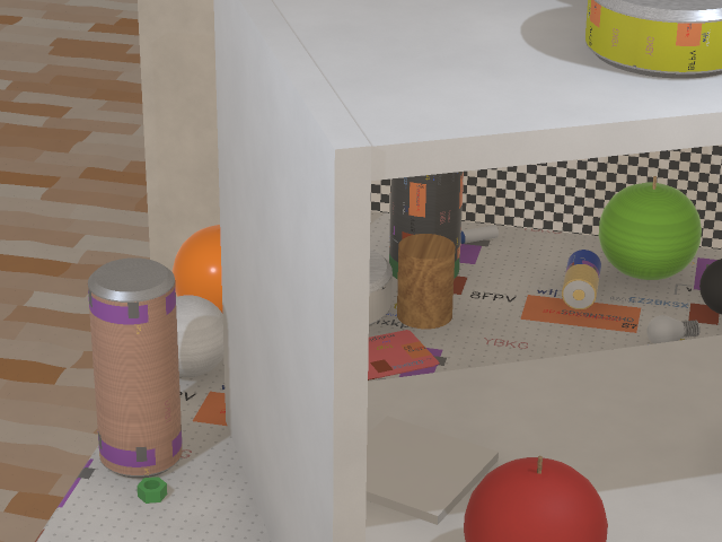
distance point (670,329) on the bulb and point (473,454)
That's roughly 22.9 centimetres.
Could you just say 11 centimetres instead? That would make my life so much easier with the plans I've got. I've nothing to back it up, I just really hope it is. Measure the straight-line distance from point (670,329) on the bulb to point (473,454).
Looks like 22.9 centimetres.
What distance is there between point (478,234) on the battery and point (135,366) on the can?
~42.1 centimetres
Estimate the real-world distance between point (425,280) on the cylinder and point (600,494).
Just about 25.5 centimetres.
